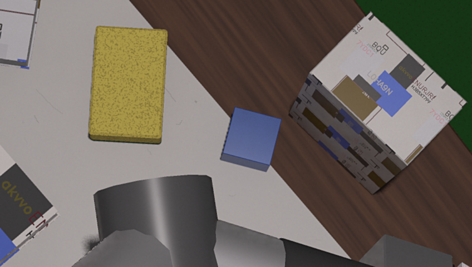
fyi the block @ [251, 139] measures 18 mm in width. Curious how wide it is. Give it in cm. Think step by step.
Real size = 1.8 cm, as given
Answer: 1.8 cm
